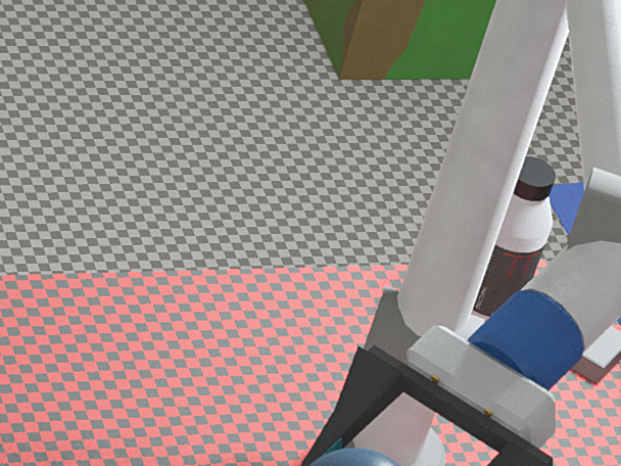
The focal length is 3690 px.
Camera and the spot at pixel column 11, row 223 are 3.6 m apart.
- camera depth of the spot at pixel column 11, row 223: 3.6 m
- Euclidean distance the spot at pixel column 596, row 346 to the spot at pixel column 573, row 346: 0.59 m
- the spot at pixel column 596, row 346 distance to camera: 2.44 m
